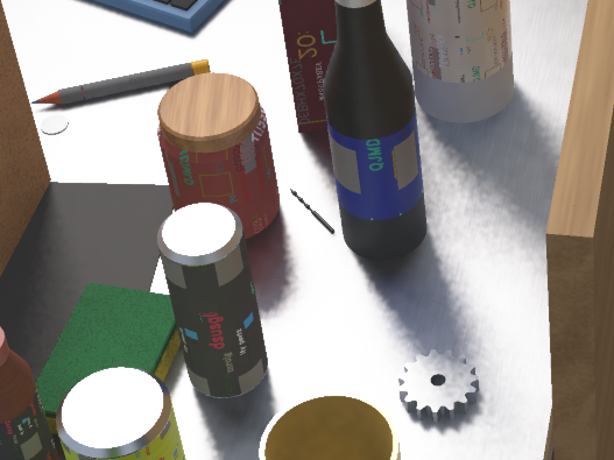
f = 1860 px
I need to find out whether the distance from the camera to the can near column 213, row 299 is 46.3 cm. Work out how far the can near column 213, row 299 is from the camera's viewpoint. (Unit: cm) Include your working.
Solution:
Real span ≈ 5.1 cm
Opposite edges: (173, 308), (254, 292)
Apparent span = √((254 − 173)² + (308 − 292)²) = 83 px
Depth = focal length × real span ÷ apparent span = 1860 × 5.1 ÷ 83 = 114.3 cm
